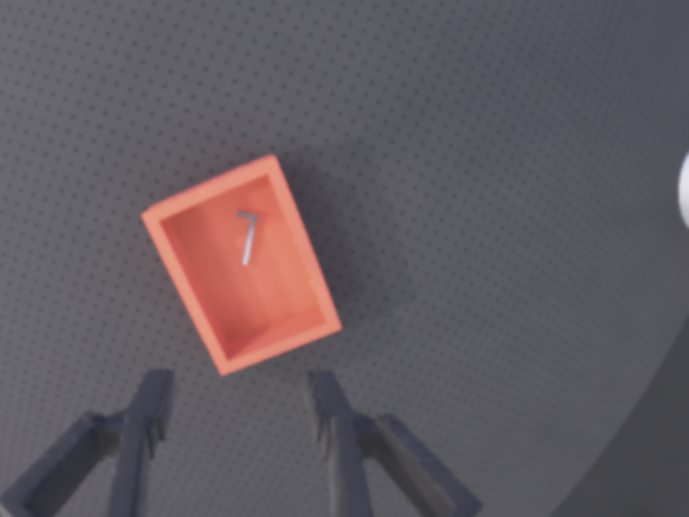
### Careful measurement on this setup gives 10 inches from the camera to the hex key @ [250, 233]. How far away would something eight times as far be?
80 inches

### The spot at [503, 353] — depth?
approximately 12.9 inches

